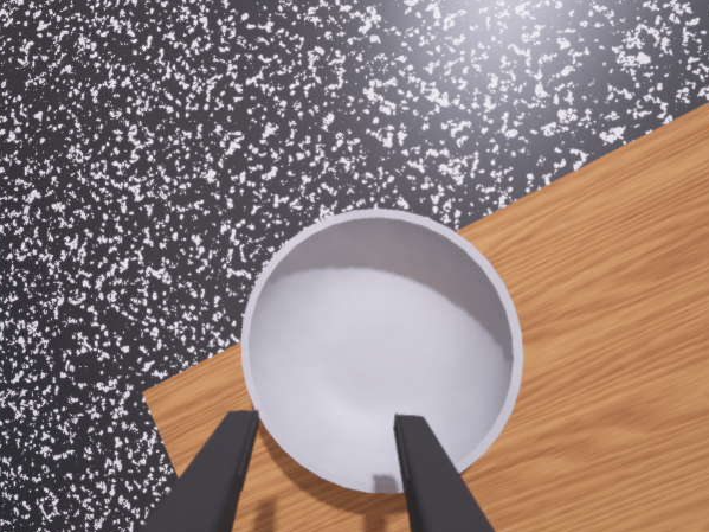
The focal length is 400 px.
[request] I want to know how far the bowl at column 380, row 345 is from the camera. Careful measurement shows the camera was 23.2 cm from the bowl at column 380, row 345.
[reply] You said it's 23.2 cm.
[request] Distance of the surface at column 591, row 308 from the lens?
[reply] The camera is 22 cm from the surface at column 591, row 308.
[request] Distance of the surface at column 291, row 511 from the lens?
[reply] Depth: 24.5 cm.
